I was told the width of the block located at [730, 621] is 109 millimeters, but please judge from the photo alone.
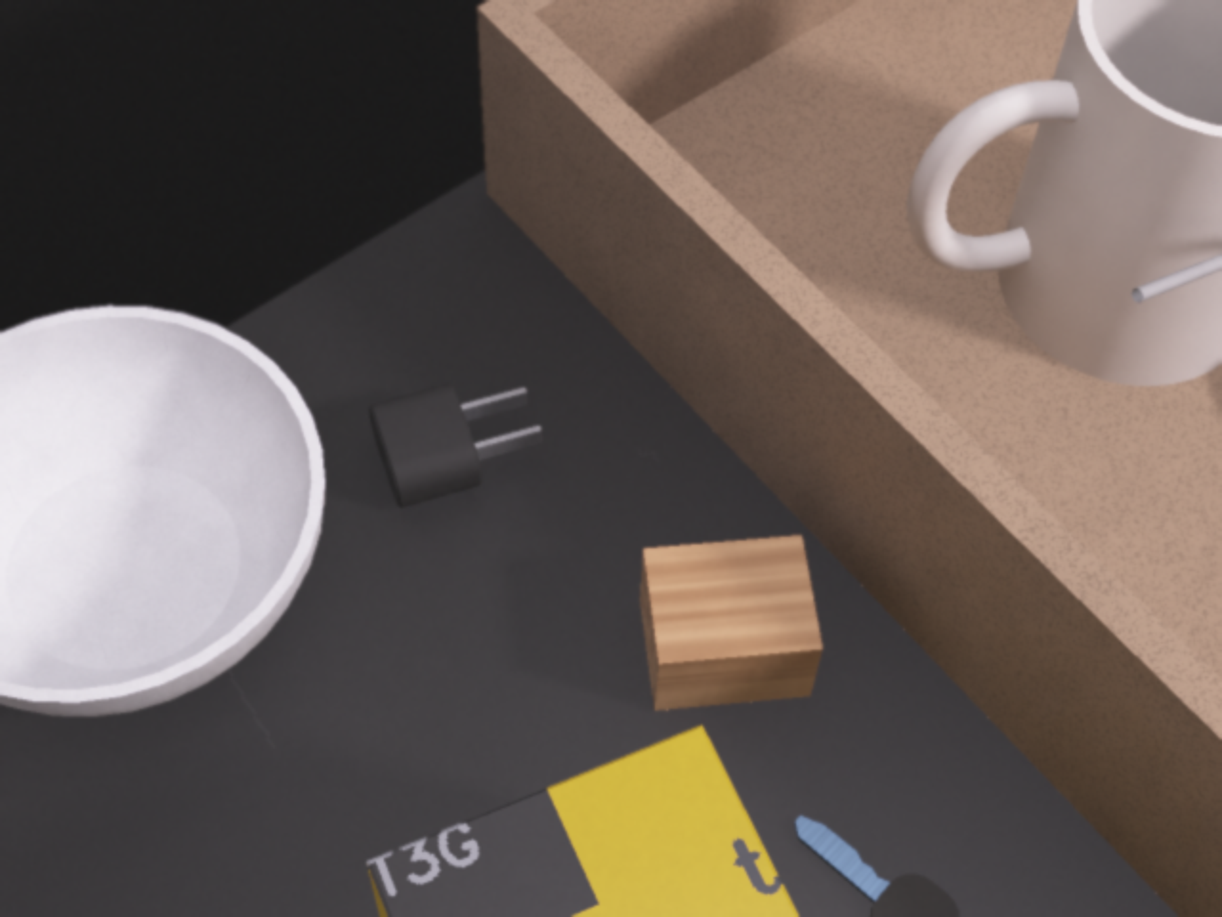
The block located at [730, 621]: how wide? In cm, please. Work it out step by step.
Distance from the camera ≈ 46.5 cm
Endpoints: (644, 630), (814, 614)
Span in the image = √((814 - 644)² + (630 - 614)²) = 171 px
Focal length ≈ 1930 px
Physical span = distance from the camera · span in the image / focal length = 46.5 · 171 / 1930 = 4.1 cm
